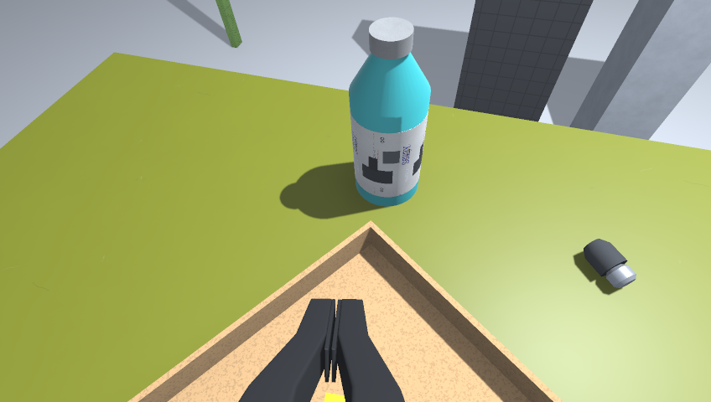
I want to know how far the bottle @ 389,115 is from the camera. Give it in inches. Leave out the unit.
10.6
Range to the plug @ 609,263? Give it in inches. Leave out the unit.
11.6
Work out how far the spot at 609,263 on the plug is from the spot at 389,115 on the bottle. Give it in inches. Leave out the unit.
8.2
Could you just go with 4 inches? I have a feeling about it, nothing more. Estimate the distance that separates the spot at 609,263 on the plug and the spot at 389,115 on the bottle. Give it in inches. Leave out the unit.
8.2
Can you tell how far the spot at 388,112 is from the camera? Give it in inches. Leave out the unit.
10.6
